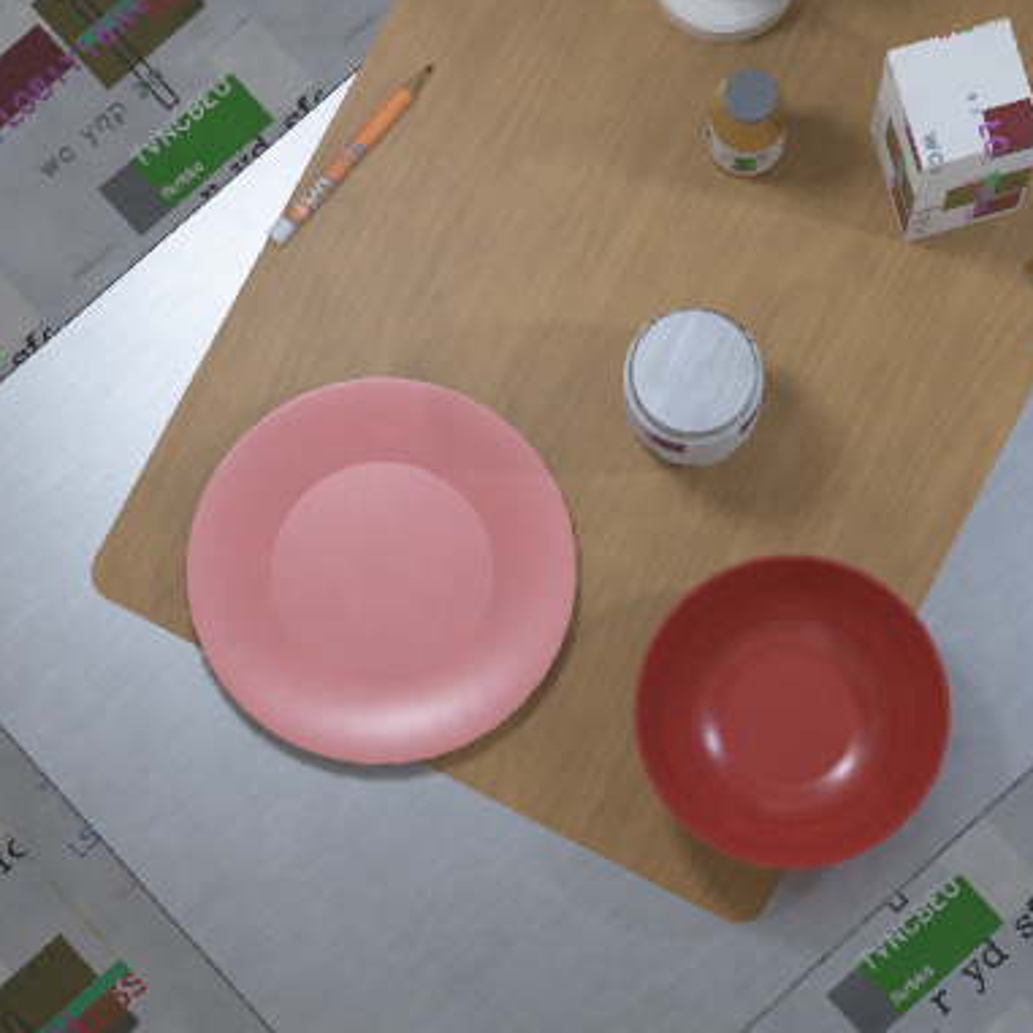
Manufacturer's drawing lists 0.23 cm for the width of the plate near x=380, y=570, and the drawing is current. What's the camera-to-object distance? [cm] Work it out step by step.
0.23 cm can't be right, so I'll go by the picture.
True size ~ 22.6 cm
Endpoints: (244, 708), (518, 434)
Size in the image = sqrt((518 - 244)**2 + (708 - 434)**2) = 387 px
Focal length ~ 5860 px
Depth = focal length * true size / size in the image = 5860 * 22.6 / 387 = 342.2 cm
